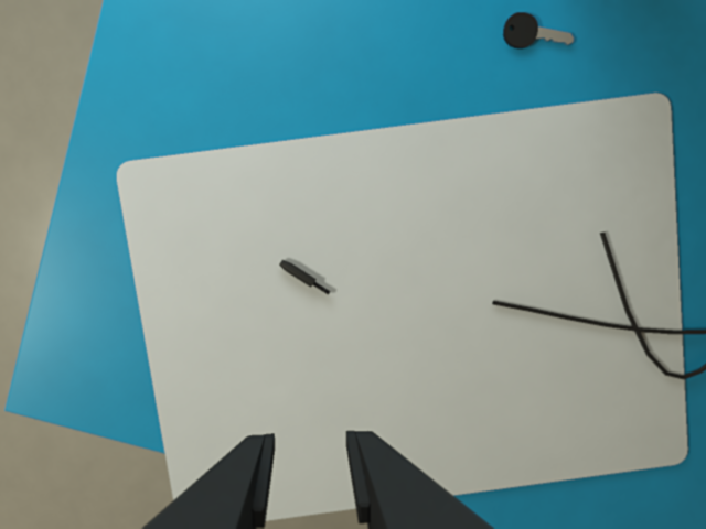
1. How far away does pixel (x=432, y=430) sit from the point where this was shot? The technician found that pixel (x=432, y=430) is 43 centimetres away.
43 centimetres.
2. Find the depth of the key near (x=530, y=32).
39.7 centimetres.
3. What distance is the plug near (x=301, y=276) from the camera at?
39.9 centimetres.
